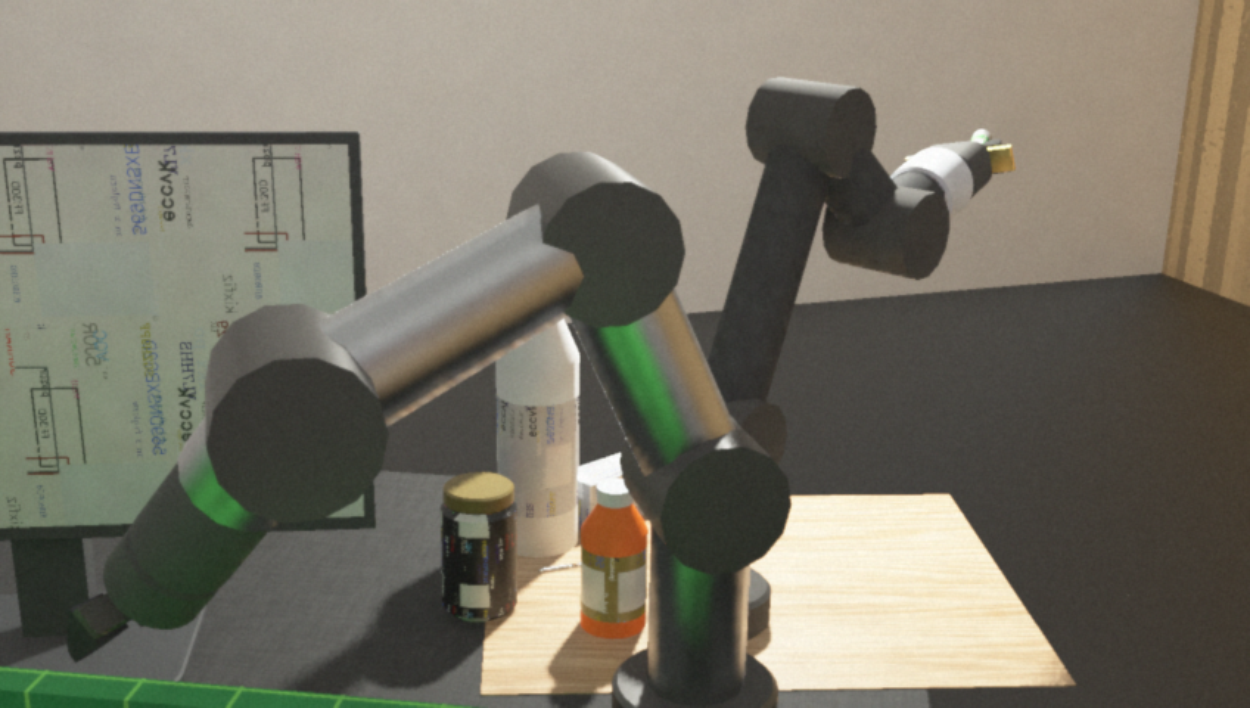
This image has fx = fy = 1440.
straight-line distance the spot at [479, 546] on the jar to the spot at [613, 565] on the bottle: 0.113 m
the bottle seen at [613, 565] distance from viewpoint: 1.175 m
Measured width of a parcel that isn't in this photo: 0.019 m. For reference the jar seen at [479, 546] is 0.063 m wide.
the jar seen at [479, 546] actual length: 0.126 m
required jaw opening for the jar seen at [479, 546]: 0.063 m
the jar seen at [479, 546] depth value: 1.195 m
